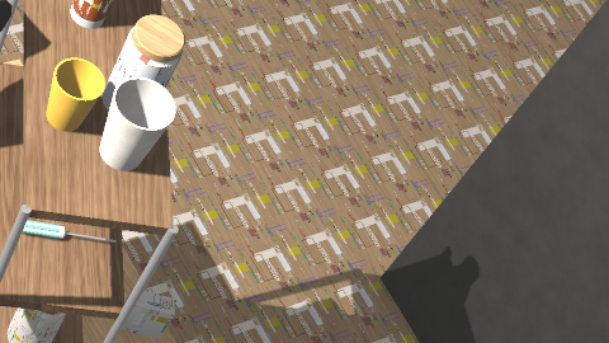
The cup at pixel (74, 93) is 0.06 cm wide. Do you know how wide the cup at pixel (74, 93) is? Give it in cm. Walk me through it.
0.06 cm can't be right, so I'll go by the picture.
Distance ~ 194.0 cm
Endpoints: (52, 80), (91, 107)
Apparent size = sqrt((91 - 52)**2 + (107 - 80)**2) = 47 px
Focal length ~ 1540 px
True size = distance * apparent size / focal length = 194.0 * 47 / 1540 = 5.9 cm
